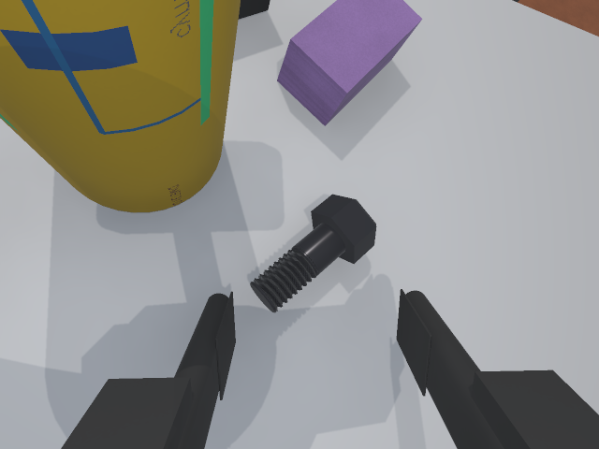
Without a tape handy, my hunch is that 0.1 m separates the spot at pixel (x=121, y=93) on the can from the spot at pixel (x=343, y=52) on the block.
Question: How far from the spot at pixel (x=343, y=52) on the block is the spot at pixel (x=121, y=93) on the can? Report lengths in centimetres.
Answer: 11.4

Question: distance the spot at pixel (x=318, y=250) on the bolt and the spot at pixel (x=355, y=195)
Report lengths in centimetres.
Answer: 4.4

